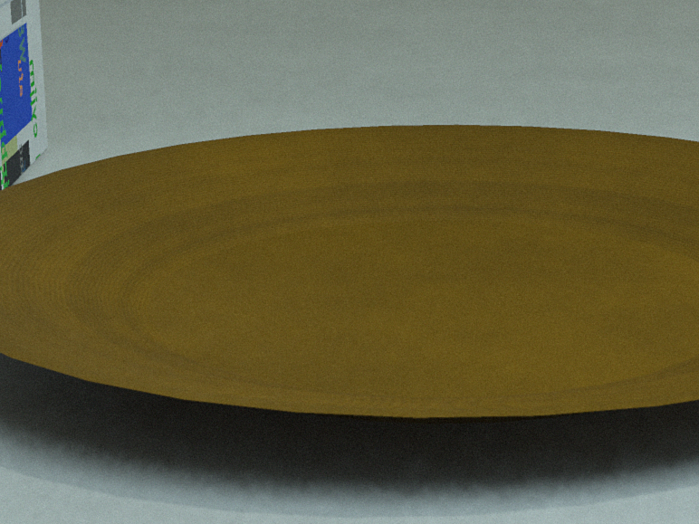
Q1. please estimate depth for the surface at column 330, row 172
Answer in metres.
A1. ~0.482 m.

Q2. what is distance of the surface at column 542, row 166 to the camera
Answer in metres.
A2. ~0.482 m.

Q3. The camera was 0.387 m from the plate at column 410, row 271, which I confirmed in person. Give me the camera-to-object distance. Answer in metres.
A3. 0.387 m.

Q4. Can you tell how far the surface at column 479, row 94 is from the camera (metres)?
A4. ~0.591 m.

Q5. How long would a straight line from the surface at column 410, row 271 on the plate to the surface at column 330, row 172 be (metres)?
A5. ~0.063 m.

